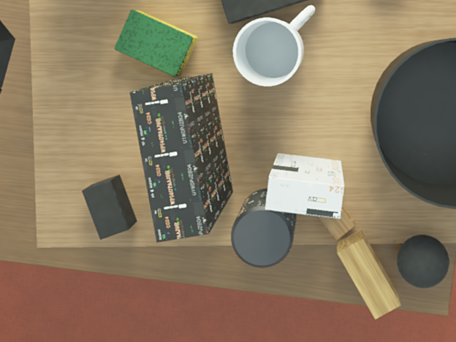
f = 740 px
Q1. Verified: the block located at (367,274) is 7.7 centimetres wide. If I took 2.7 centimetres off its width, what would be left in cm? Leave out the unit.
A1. 5

